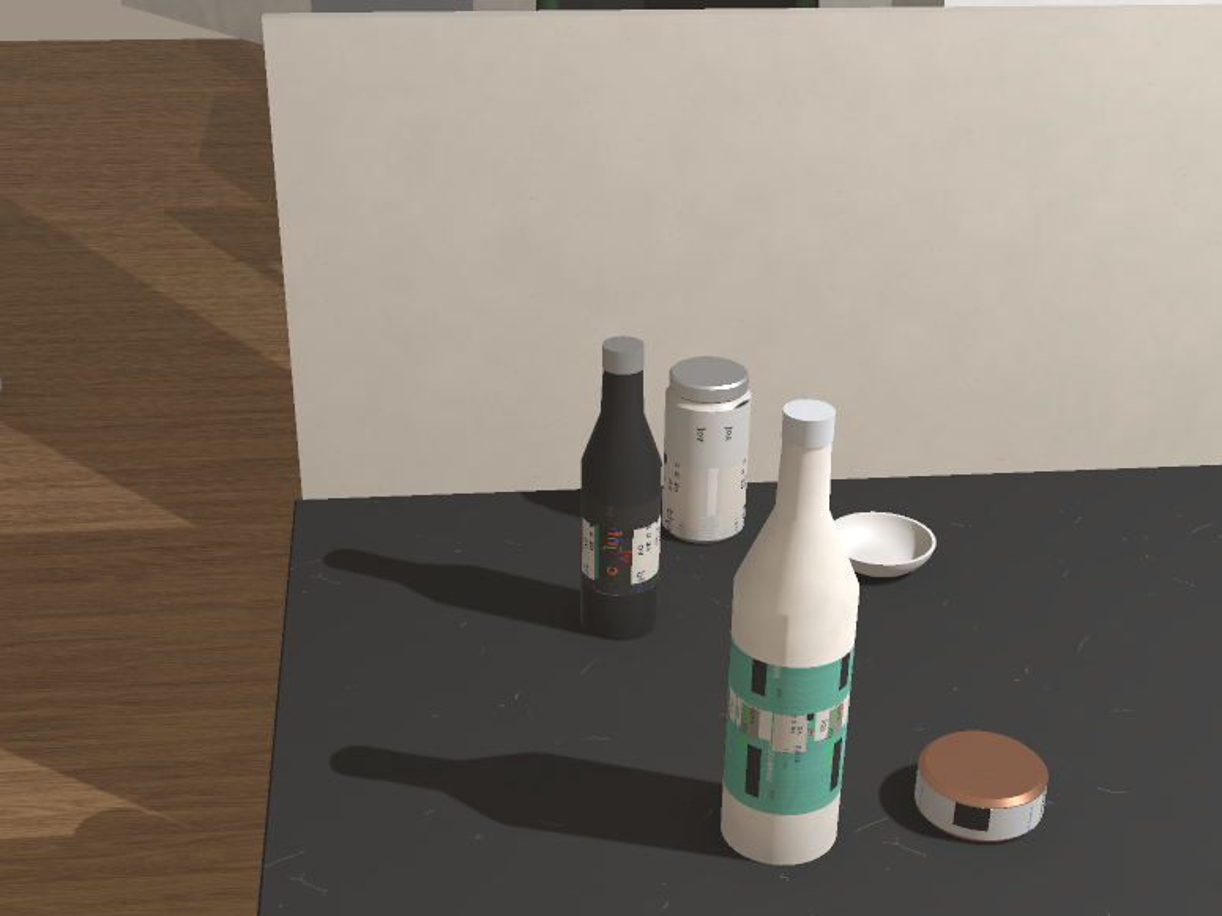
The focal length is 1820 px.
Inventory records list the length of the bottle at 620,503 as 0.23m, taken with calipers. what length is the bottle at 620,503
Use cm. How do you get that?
Real size = 23.0 cm (as stated)
Answer: 23.0 cm
